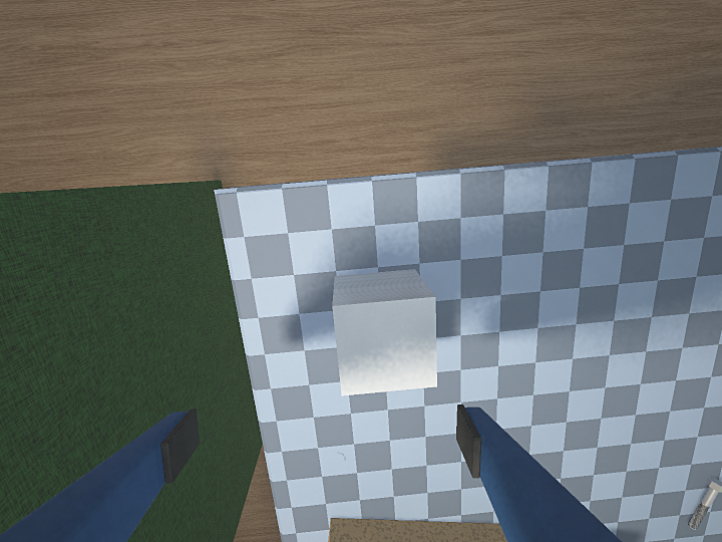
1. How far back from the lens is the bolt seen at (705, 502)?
About 18.7 cm from the camera.
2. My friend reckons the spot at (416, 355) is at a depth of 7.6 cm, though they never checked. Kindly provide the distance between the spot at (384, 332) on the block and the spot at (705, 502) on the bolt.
The distance is about 21.8 cm.
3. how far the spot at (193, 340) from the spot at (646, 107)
That's roughly 127.7 cm.
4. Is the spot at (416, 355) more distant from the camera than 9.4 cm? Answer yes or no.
yes
